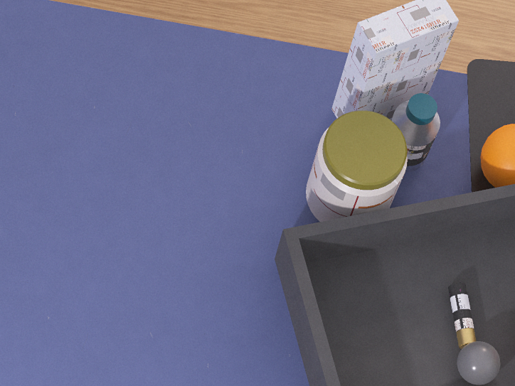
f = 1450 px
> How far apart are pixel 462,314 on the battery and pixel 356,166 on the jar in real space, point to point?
Roughly 0.19 m.
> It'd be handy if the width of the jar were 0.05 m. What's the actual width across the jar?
Roughly 0.09 m.
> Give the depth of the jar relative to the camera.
Roughly 1.4 m.
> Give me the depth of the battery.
Roughly 1.45 m.
